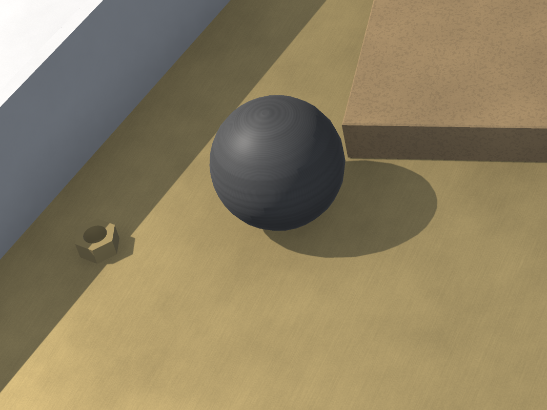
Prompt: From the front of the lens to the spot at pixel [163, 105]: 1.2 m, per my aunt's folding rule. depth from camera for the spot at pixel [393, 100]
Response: The spot at pixel [393, 100] has a depth from the camera of 1.107 m.

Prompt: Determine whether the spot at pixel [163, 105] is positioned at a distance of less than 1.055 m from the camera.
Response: No

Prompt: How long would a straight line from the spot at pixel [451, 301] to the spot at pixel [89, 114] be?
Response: Measured in 3D, the distance from the spot at pixel [451, 301] to the spot at pixel [89, 114] is 0.32 m.

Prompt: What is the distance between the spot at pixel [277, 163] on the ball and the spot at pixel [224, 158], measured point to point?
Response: Measured point to point, the spot at pixel [277, 163] on the ball and the spot at pixel [224, 158] are 0.039 m apart.

